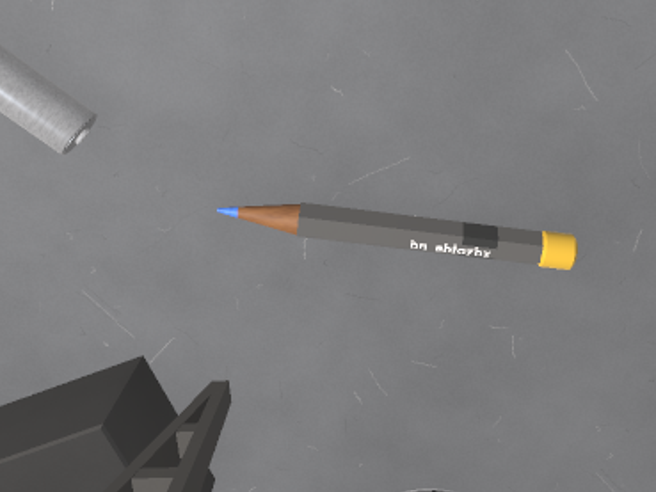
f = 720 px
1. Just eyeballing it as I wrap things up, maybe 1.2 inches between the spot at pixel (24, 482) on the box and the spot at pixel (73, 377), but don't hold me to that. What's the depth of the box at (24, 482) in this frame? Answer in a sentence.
The distance between the lens and the box at (24, 482) is 8.5 inches.
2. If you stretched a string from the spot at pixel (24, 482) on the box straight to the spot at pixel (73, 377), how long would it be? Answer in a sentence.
The straight-line distance between the spot at pixel (24, 482) on the box and the spot at pixel (73, 377) is 1.4 inches.
